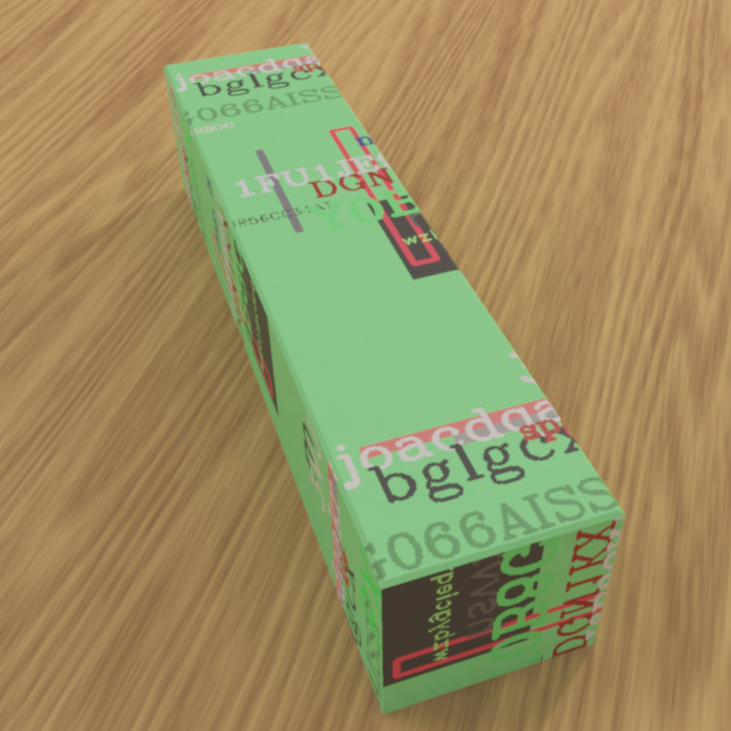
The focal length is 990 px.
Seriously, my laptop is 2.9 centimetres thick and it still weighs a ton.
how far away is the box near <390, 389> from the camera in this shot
17.8 centimetres
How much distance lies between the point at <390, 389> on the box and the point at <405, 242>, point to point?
4.4 centimetres
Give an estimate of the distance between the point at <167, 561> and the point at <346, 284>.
6.6 centimetres
